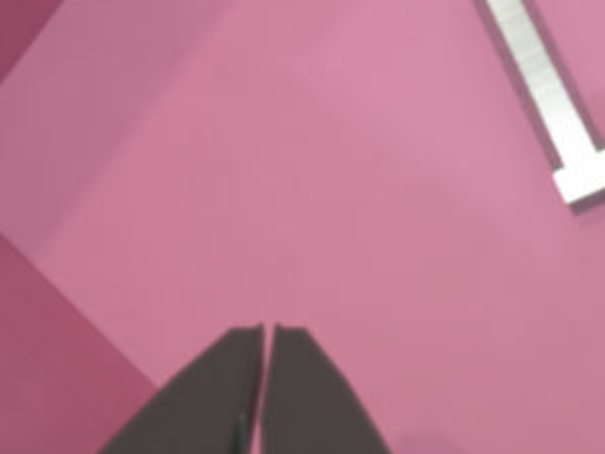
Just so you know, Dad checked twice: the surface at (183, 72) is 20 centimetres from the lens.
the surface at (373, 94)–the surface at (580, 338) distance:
6.9 centimetres
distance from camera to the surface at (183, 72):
20 centimetres
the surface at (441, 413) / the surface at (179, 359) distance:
6.1 centimetres
